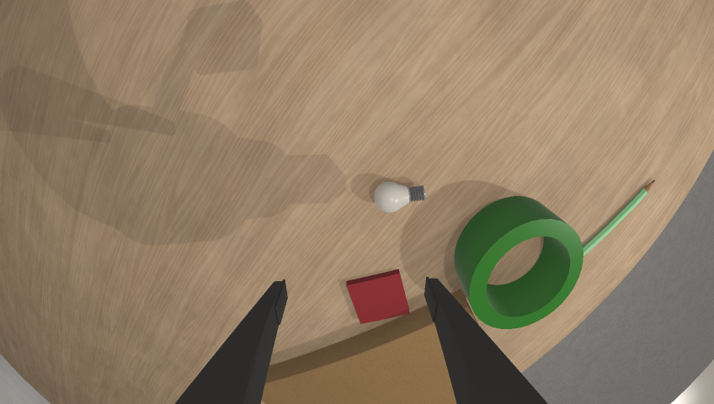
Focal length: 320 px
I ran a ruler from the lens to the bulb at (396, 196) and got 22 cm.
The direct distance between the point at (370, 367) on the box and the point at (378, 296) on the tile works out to 7.4 cm.
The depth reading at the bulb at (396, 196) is 22 cm.
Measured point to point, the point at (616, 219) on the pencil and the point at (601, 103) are 11.4 cm apart.
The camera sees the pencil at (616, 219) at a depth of 24 cm.
